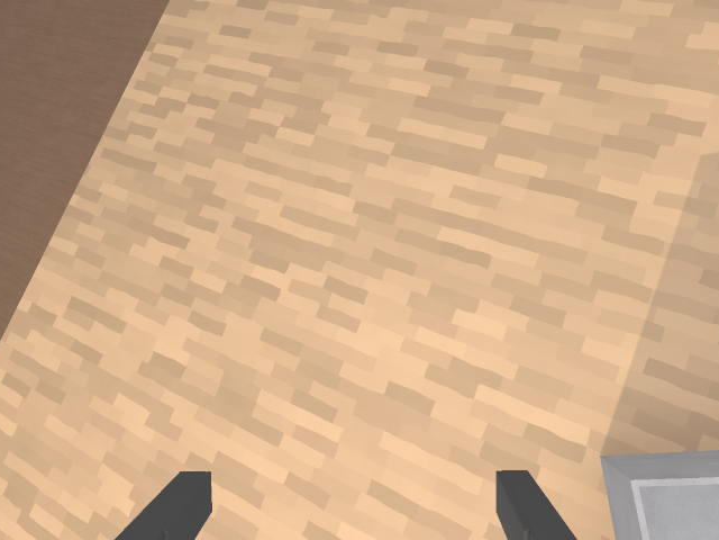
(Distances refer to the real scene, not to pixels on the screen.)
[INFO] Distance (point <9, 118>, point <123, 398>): 2163 mm
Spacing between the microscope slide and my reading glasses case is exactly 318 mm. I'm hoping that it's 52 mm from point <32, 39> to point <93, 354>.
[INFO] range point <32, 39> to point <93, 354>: 2301 mm
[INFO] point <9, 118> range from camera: 1995 mm
